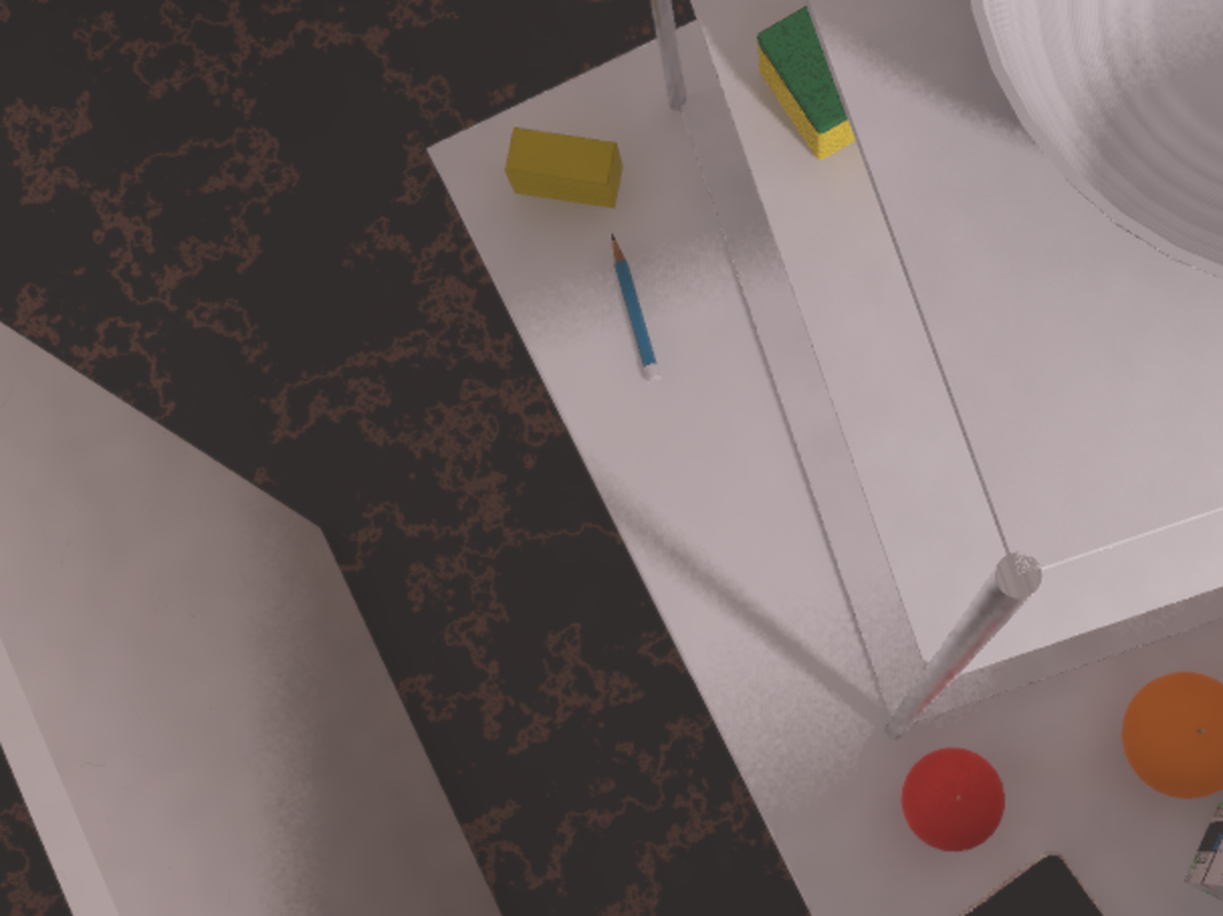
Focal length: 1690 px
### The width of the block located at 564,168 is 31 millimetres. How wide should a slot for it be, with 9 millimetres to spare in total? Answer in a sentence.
That comes to 40 millimetres.

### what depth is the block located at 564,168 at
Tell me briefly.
832 millimetres from the camera.

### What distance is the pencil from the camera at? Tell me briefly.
844 millimetres from the camera.

